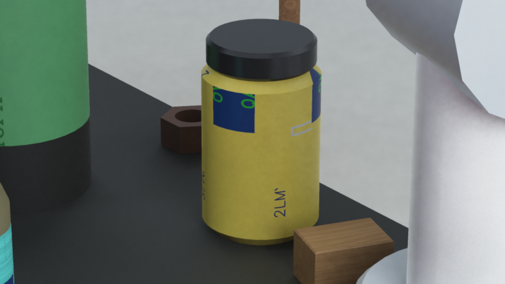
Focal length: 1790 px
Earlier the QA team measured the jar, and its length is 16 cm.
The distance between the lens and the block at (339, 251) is 118.4 cm.
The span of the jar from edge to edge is 8.3 cm.
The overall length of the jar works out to 16 cm.
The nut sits 140.9 cm from the camera.
